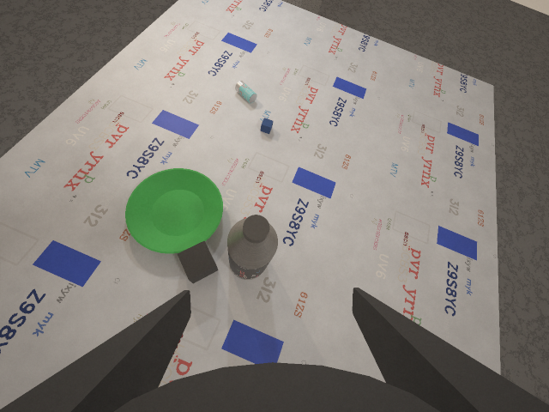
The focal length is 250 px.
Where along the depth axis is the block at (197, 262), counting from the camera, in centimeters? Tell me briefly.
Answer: Around 38.3cm.
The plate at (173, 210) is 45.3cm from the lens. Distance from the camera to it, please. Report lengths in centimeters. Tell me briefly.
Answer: 45.3cm.
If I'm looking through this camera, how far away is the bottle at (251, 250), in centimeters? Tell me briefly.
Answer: 29.4cm.
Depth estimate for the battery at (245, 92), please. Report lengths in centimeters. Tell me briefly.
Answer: Depth: 57.3cm.
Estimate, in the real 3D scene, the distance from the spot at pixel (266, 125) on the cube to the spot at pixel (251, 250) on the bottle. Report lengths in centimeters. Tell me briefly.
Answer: I get 33.8cm.
